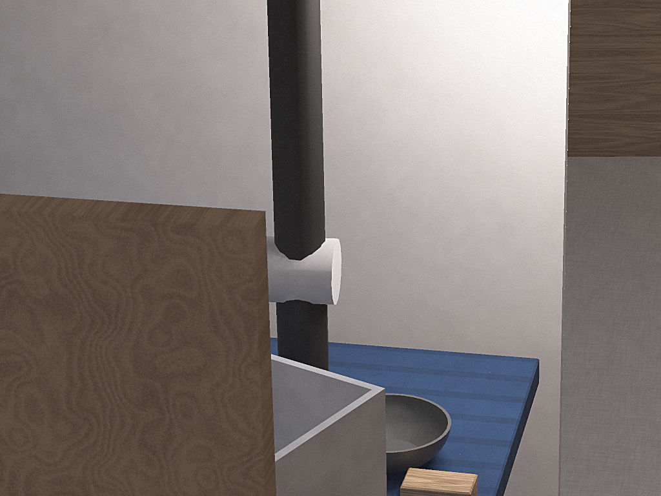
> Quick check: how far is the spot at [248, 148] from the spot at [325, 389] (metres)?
0.65 metres.
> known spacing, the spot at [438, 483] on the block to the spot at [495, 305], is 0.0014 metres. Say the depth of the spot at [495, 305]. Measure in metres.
2.25 metres.
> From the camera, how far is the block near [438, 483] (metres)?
1.87 metres.
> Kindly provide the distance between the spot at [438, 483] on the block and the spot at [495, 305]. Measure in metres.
About 0.41 metres, going by the photo. Is 0.0014 metres a typo?
